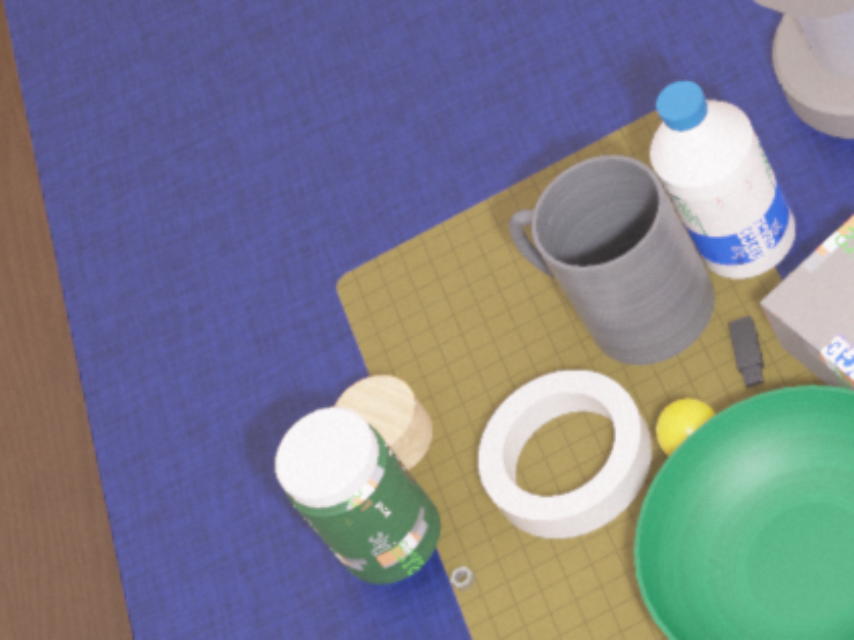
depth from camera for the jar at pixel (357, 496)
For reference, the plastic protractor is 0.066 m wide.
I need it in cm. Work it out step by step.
Physical size ≈ 6.6 cm
Opposite edges: (316, 531), (398, 461)
Size in the image = √((398 - 316)² + (531 - 461)²) = 108 px
Focal length ≈ 2550 px
Depth = focal length · physical size / size in the image = 2550 · 6.6 / 108 = 155.8 cm
